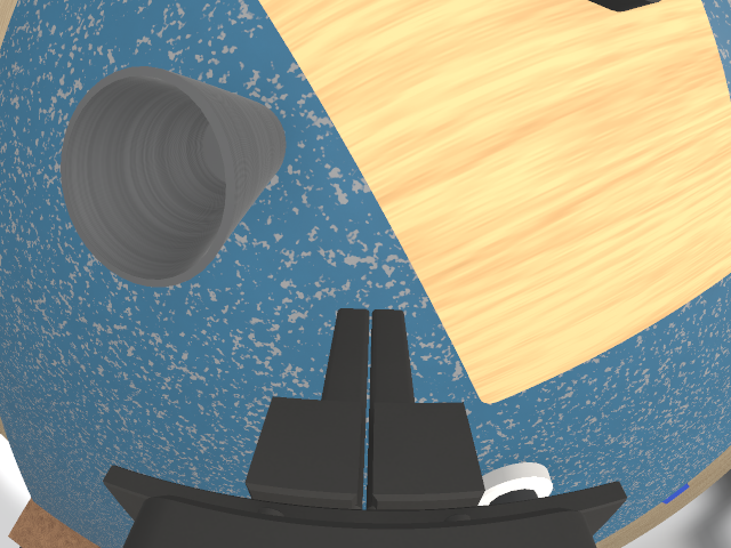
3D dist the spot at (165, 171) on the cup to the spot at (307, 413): 13.8 centimetres.
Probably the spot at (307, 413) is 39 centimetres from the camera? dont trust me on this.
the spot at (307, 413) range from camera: 7.8 centimetres.
